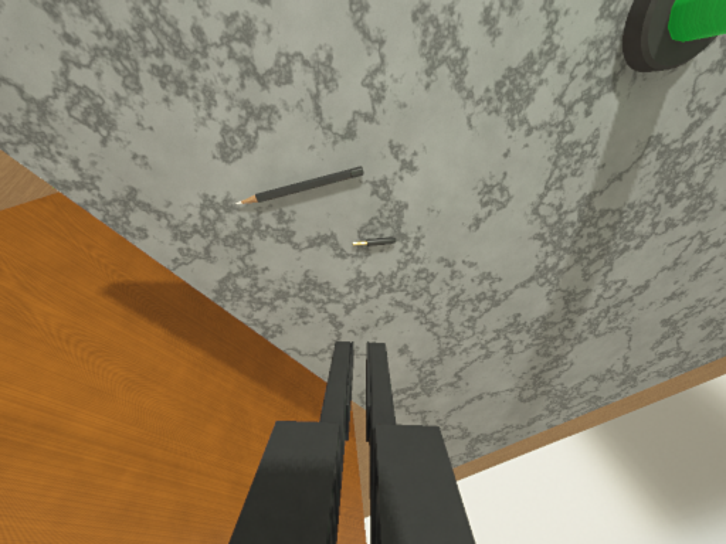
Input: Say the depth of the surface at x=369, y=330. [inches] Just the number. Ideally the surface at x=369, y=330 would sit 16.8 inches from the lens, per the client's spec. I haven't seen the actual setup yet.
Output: 15.8
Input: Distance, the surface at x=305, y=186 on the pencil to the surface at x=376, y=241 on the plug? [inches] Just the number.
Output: 4
